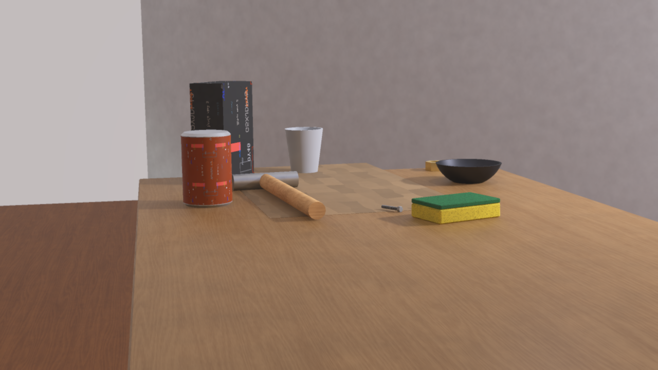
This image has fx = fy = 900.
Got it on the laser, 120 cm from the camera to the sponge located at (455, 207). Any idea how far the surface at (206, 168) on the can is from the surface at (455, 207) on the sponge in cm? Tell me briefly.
It comes to 37.5 cm.
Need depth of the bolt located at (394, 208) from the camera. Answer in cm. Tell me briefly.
Depth: 129 cm.
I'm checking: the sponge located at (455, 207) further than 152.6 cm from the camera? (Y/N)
N.
